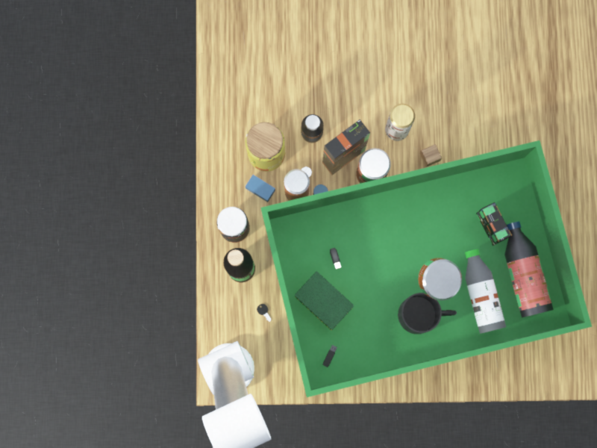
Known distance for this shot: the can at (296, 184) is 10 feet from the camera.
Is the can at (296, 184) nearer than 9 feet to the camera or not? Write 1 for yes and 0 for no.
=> 0
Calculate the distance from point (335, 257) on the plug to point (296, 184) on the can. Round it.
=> 1 foot
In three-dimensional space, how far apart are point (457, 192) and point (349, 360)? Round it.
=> 2 feet
